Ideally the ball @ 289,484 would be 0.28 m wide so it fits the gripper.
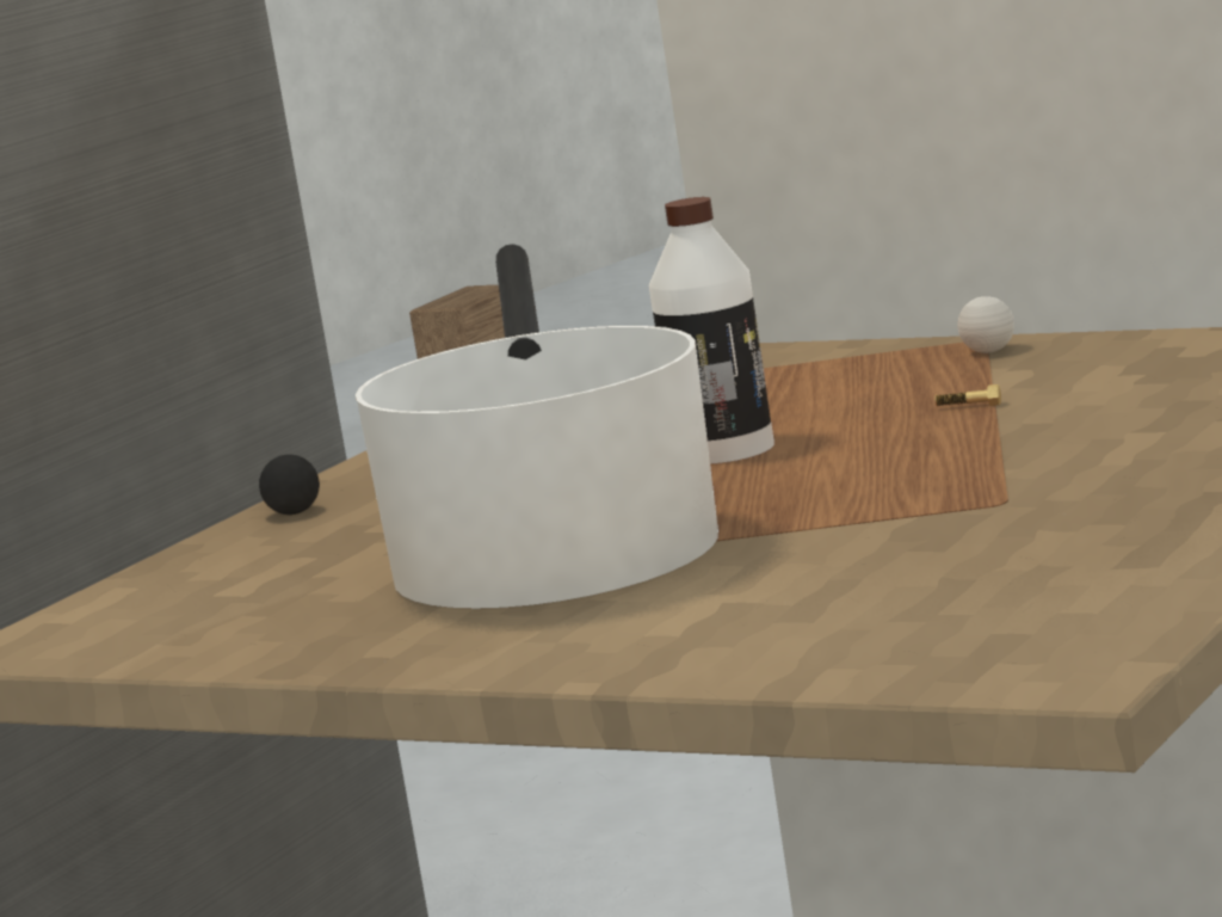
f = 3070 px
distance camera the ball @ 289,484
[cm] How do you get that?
Real span ≈ 3.9 cm
Edges: (259, 484), (319, 484)
Span in the image = 319 - 259 = 60 px
Depth = focal length · real span / span in the image = 3070 · 3.9 / 60 = 199.6 cm
